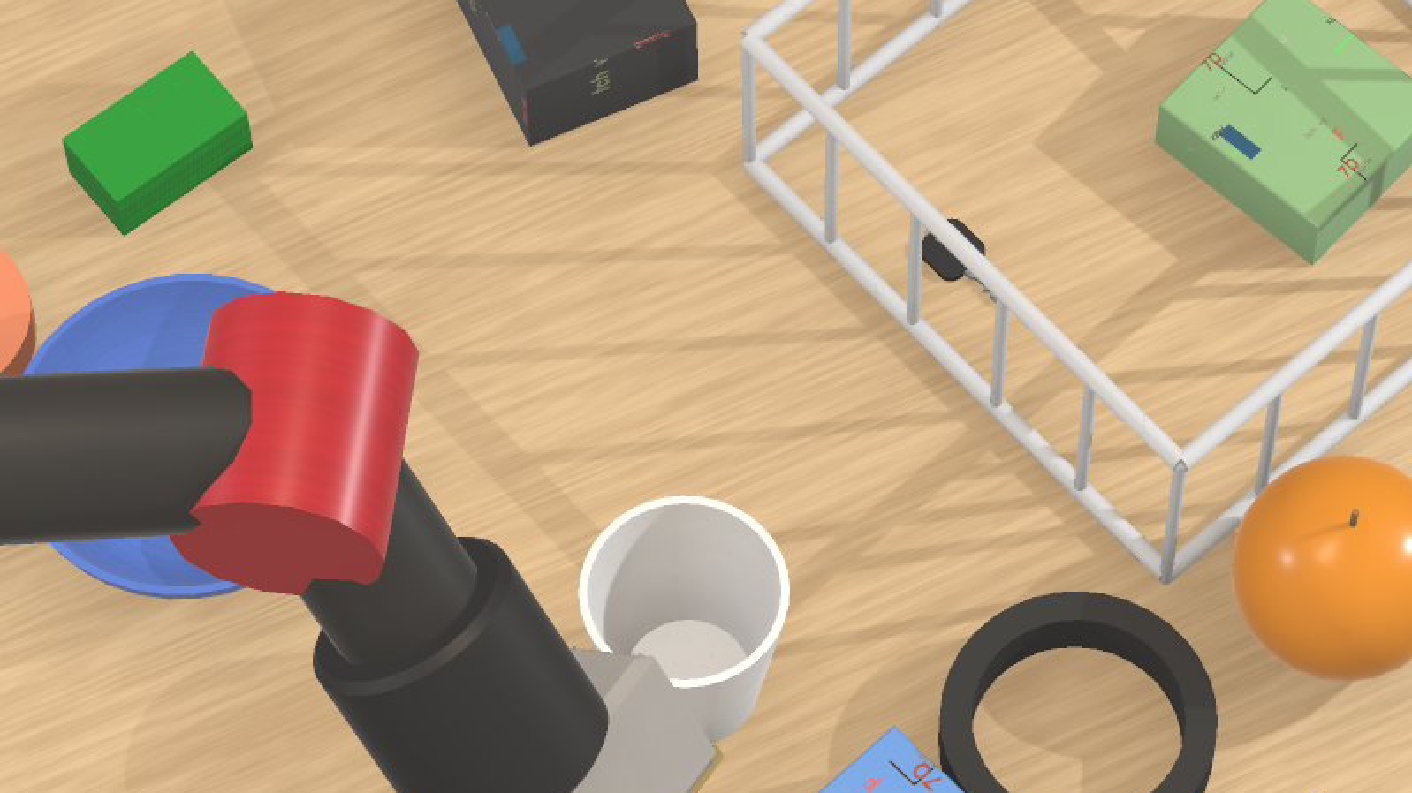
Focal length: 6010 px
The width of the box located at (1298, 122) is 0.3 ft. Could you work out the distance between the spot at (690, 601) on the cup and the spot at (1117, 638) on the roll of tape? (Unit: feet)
0.6
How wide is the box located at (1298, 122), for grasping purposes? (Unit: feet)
0.3
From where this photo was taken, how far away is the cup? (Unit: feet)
7.8
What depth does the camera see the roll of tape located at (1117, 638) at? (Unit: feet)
7.8
